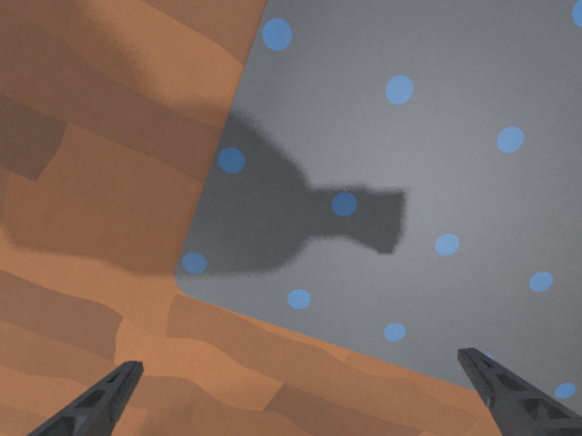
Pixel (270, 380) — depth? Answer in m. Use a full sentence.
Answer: The camera sees pixel (270, 380) at a depth of 0.211 metres.
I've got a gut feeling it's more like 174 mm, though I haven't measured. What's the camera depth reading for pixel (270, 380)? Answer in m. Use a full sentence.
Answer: Seen from the camera, pixel (270, 380) lies at a depth of 0.211 metres.
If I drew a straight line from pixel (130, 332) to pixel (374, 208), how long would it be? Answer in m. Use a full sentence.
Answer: The 3D distance between pixel (130, 332) and pixel (374, 208) comes to 0.137 metres.
